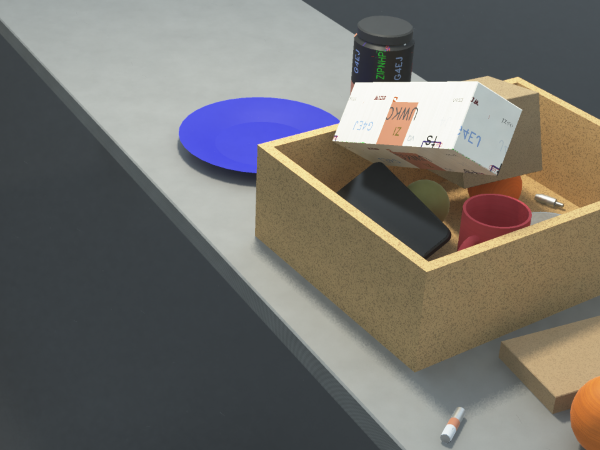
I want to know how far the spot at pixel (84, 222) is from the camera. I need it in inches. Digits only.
102.8
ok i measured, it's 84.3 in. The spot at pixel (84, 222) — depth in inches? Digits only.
84.3
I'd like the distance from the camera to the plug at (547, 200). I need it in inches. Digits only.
46.3
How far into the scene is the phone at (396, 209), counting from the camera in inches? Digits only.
41
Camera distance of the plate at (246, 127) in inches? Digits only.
51.3
